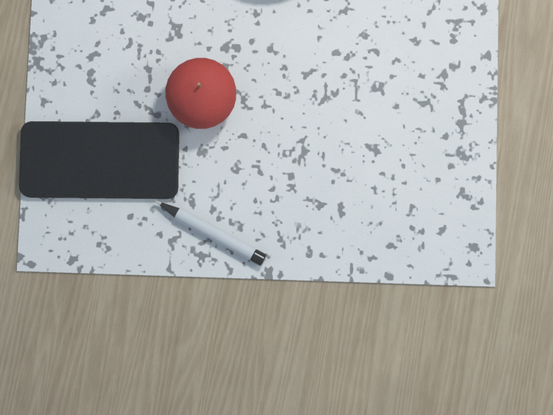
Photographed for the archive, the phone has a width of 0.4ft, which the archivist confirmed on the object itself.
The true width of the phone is 0.4ft.
